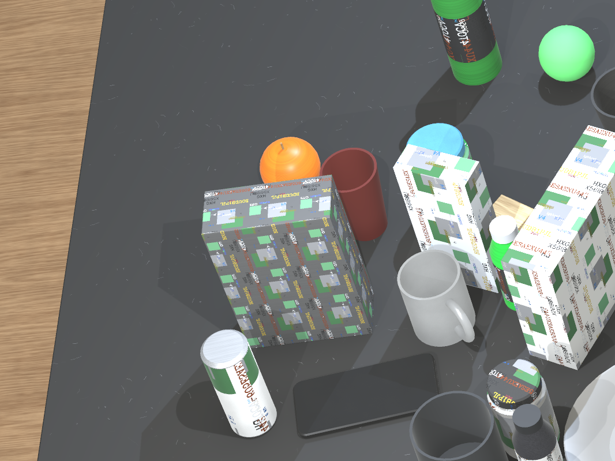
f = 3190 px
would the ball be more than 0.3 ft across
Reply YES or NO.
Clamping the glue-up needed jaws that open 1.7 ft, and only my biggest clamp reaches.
NO.
